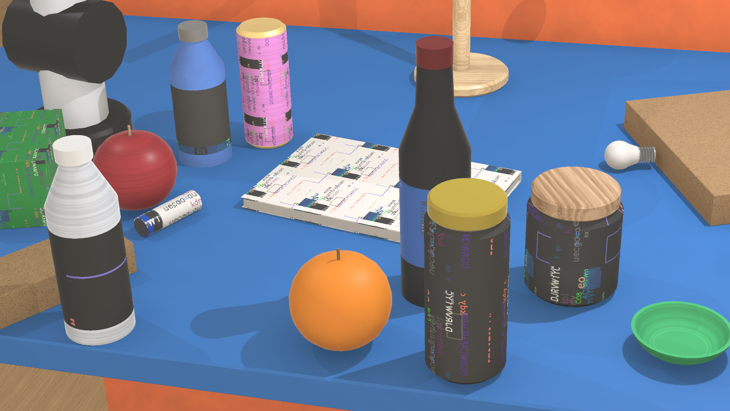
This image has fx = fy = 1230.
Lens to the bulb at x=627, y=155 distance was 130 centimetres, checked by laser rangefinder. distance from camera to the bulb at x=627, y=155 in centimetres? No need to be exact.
Depth: 130 centimetres.
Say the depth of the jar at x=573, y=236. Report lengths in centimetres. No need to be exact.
105 centimetres from the camera.
